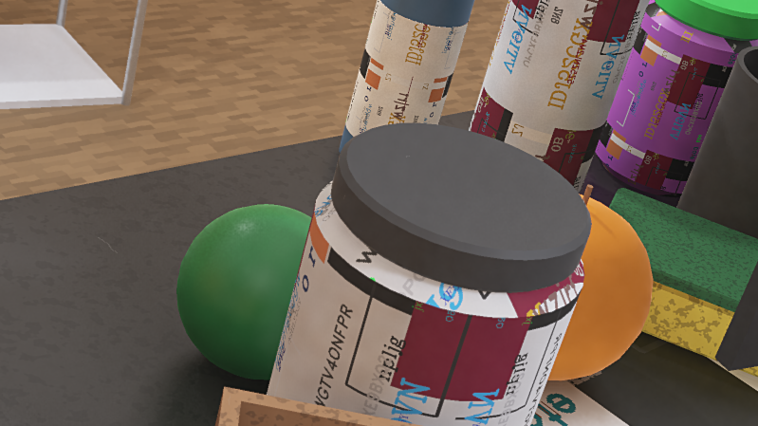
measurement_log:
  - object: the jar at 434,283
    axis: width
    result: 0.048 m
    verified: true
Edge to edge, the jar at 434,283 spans 0.048 m.
